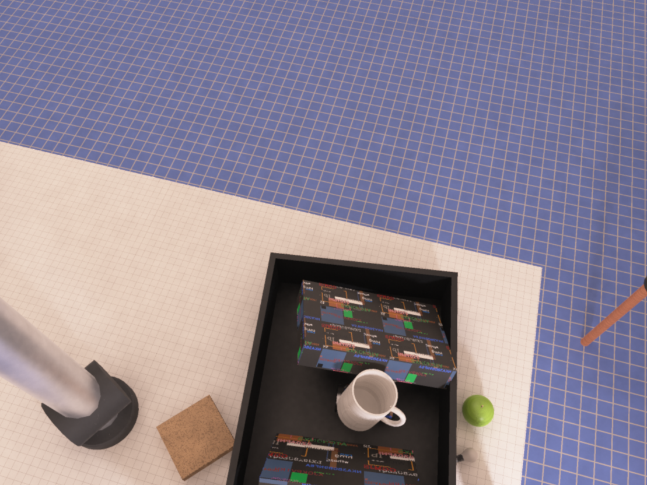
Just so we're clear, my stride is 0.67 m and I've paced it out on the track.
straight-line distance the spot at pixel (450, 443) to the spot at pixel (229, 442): 0.43 m
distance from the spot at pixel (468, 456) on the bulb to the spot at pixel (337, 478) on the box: 0.3 m
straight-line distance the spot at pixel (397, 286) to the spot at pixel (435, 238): 0.87 m
